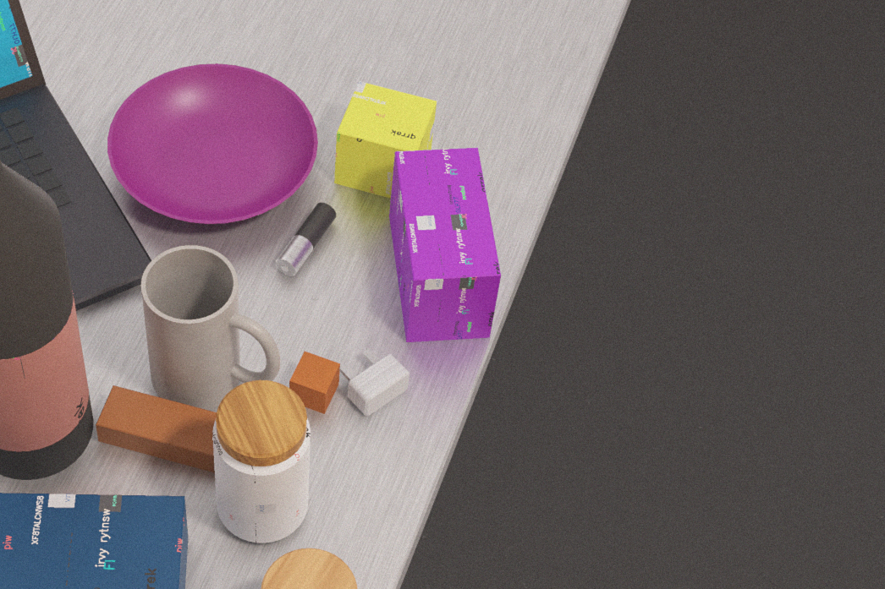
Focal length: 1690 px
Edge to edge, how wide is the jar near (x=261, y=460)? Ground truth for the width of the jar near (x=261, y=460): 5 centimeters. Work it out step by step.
Actual span = 5.0 cm (from the question)
So the width is 5.0 cm.
